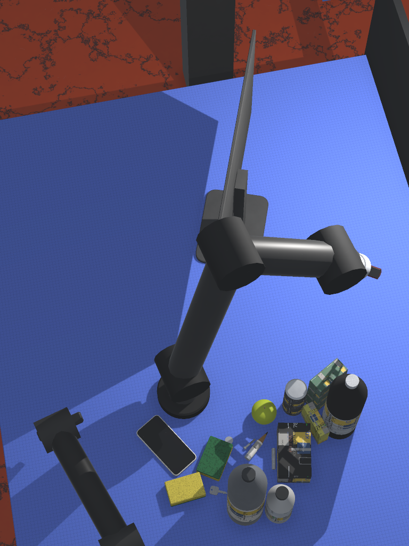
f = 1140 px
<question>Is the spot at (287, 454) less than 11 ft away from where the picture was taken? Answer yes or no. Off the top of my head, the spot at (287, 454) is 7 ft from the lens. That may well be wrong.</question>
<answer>yes</answer>
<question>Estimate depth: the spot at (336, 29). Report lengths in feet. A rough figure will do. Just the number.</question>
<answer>14</answer>
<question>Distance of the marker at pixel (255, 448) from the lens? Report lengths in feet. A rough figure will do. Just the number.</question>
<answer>9</answer>
